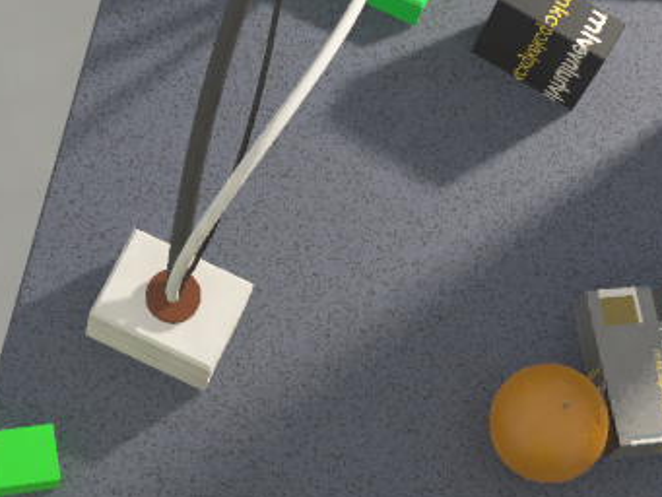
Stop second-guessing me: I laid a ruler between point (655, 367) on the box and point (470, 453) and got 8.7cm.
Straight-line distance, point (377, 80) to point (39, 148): 66.3cm.
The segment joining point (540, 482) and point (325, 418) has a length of 9.3cm.
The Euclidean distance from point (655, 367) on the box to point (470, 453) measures 8.7cm.
